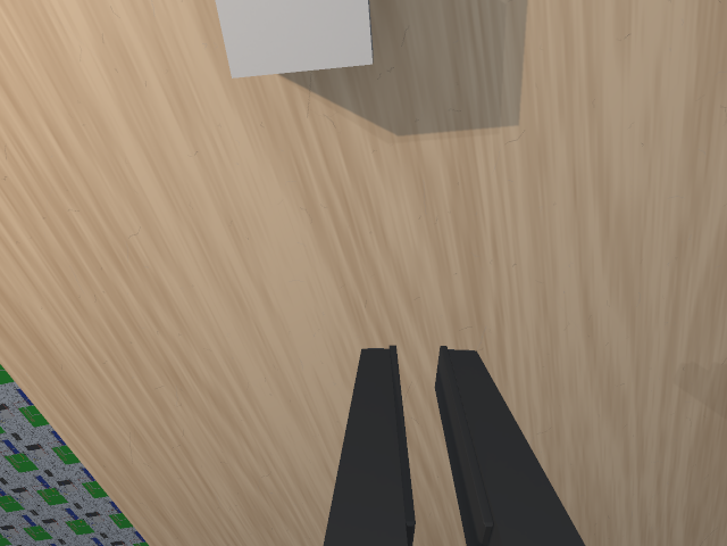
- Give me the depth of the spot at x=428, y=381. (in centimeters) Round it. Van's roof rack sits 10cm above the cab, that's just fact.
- about 26cm
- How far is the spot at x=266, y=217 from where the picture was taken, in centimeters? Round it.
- about 22cm
